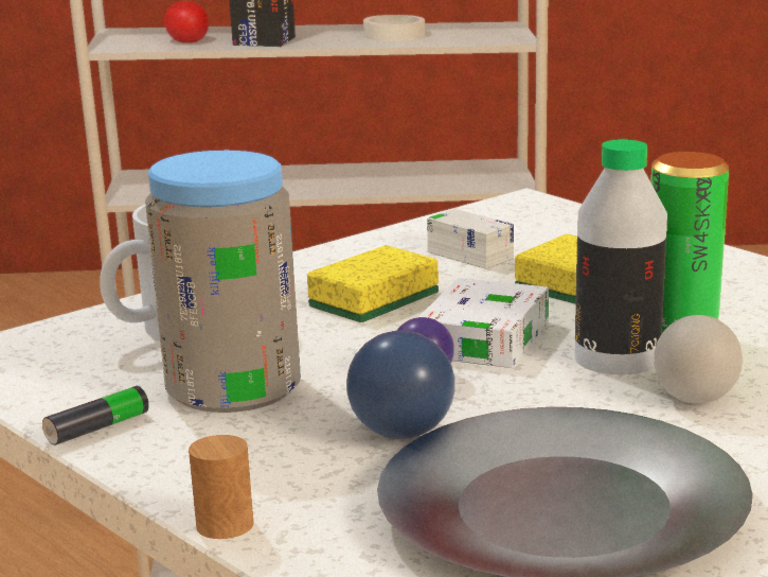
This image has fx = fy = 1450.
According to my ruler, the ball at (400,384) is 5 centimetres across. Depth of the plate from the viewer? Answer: 64.3 centimetres
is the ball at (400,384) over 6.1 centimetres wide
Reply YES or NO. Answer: NO
